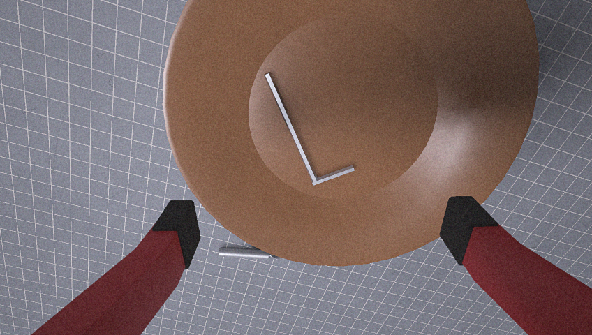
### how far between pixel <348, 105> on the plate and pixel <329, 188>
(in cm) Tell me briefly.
Between pixel <348, 105> on the plate and pixel <329, 188>, the distance is 5.9 cm.

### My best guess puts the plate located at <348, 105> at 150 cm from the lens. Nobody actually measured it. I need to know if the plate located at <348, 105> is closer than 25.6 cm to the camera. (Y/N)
Y.

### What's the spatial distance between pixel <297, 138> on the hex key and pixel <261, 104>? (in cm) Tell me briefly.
A string stretched from pixel <297, 138> on the hex key to pixel <261, 104> would measure 3 cm.

